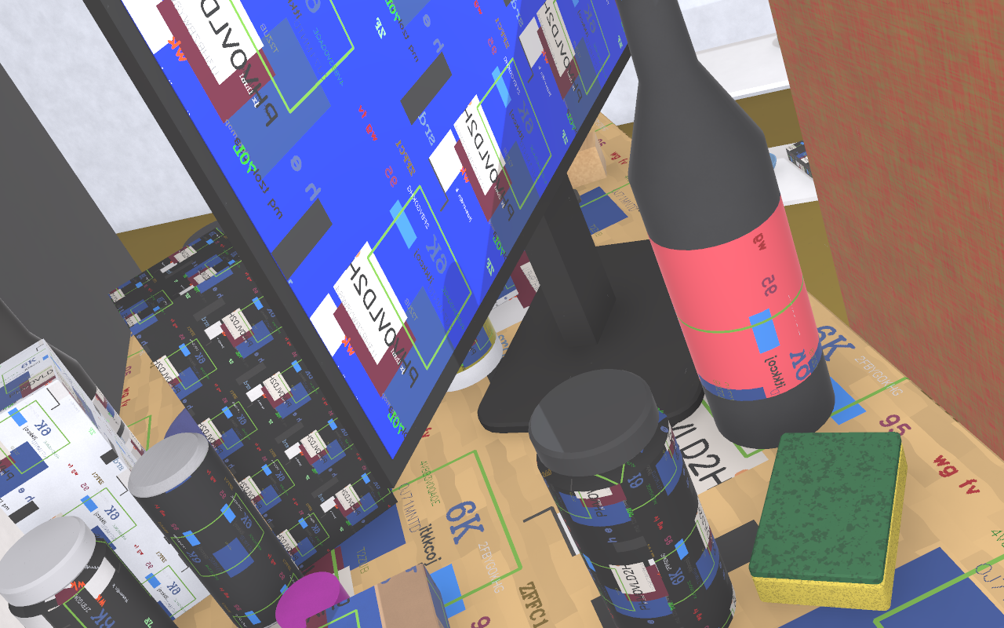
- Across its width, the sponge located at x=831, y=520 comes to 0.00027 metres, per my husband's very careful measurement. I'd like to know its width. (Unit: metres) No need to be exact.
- 0.00027 metres can't be right. It looks like about 0.07 metres.
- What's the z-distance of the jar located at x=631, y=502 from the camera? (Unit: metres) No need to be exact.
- 0.47 metres
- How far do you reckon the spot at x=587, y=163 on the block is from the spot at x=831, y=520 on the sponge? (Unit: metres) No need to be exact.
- 0.53 metres
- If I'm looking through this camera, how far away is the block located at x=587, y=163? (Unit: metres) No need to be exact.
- 0.99 metres
